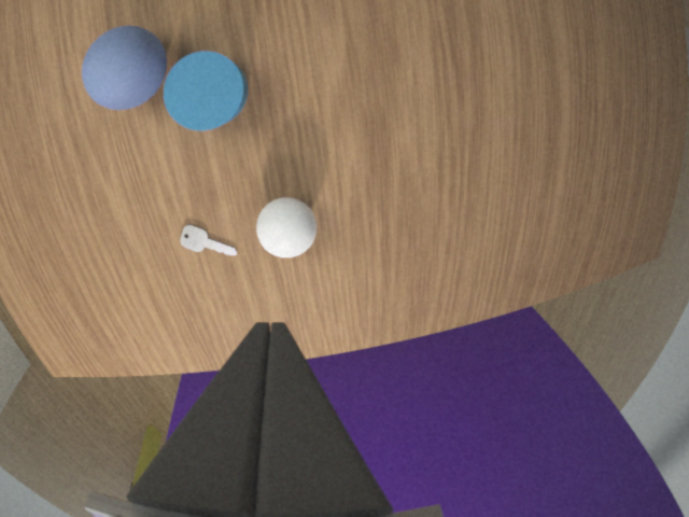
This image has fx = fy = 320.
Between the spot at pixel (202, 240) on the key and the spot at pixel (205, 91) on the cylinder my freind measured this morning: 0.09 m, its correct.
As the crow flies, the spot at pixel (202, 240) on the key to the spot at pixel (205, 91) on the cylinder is 0.09 m.
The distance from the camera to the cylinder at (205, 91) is 0.12 m.
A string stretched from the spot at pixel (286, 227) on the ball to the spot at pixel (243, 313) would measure 0.09 m.
